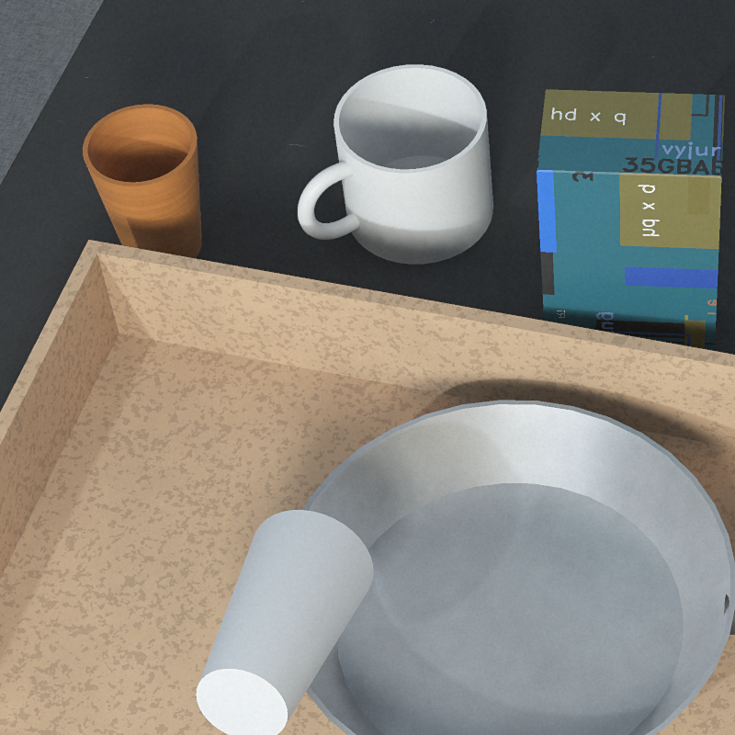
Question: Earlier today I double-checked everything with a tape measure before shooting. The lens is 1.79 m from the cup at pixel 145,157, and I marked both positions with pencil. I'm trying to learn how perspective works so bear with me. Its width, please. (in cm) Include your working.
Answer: Depth = 179.0 cm (as stated)
Endpoints: (95, 185), (199, 180)
Size in pixels = √((199 - 95)² + (185 - 180)²) = 104 px
Focal length ≈ 2310 px
True size = depth · size in pixels / focal length = 179.0 · 104 / 2310 = 8.1 cm
